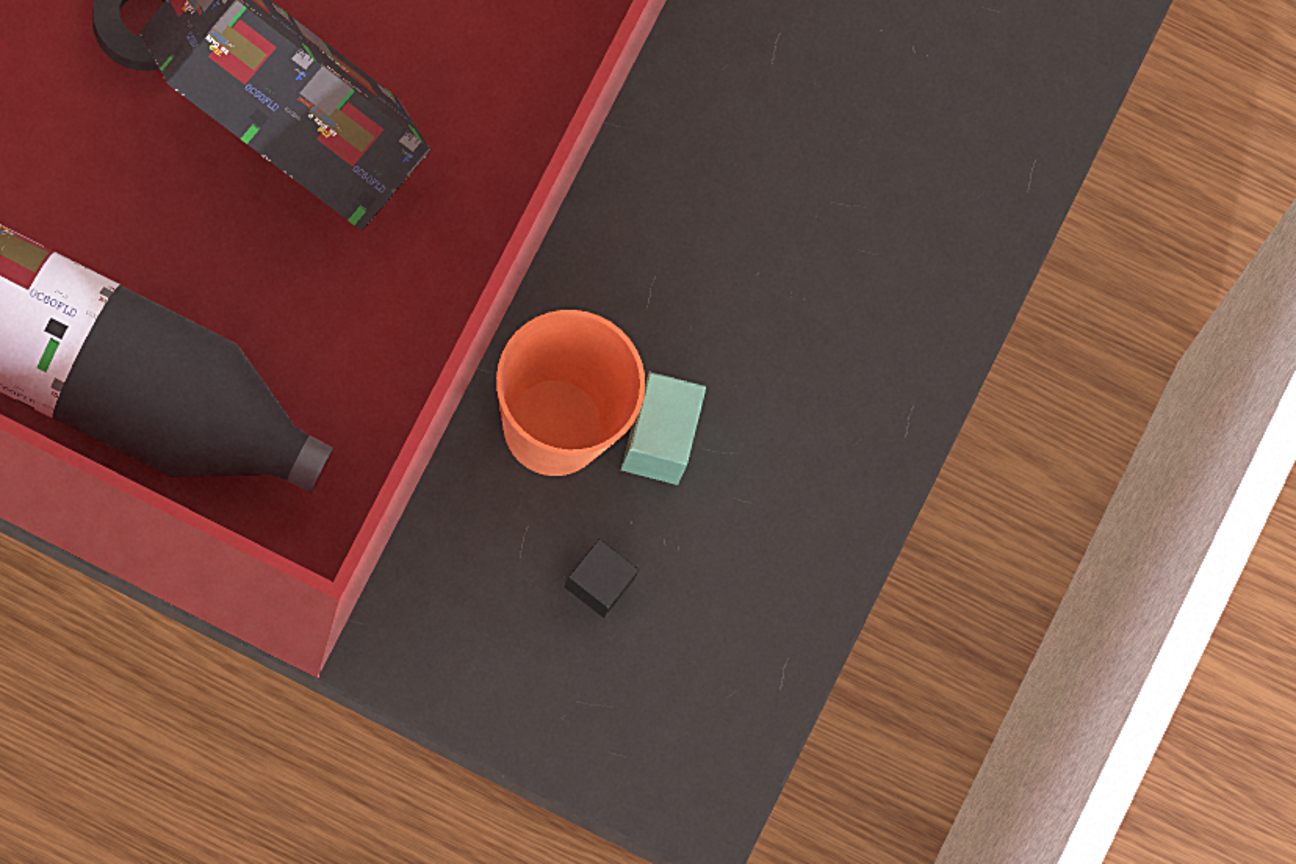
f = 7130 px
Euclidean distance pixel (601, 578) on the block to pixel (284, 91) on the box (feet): 1.1
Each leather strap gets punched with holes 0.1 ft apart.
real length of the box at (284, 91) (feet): 0.6
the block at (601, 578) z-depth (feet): 13.8
